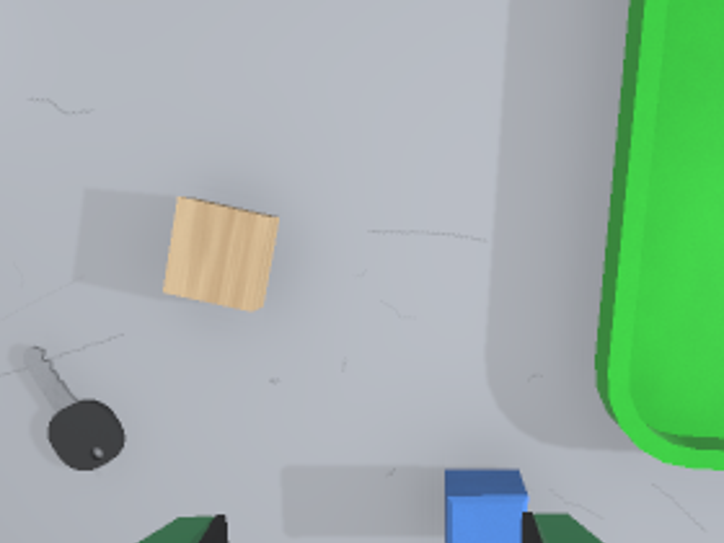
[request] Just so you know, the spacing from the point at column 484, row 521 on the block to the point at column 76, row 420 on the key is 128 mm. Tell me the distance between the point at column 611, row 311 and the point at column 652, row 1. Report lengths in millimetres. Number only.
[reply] 82
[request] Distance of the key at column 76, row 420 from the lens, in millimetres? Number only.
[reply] 215
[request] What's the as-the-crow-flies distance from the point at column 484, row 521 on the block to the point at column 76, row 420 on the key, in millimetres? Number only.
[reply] 128
